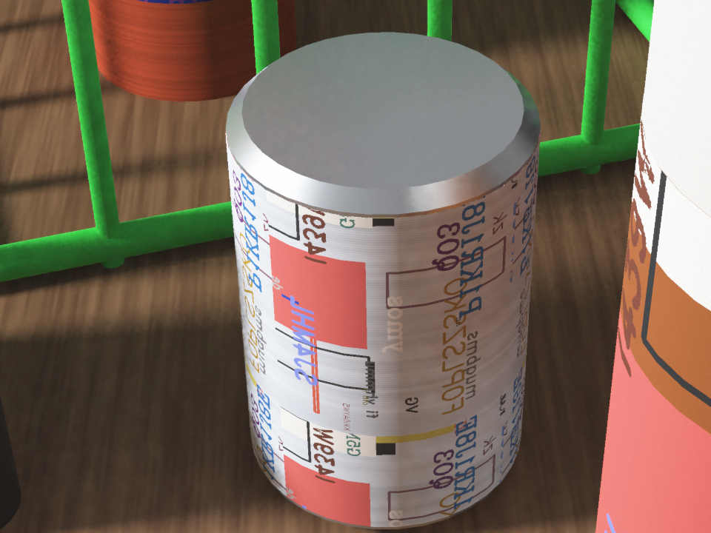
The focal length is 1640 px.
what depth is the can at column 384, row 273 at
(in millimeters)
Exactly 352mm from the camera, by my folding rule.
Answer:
352 mm
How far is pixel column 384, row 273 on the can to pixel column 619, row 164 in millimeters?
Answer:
195 mm
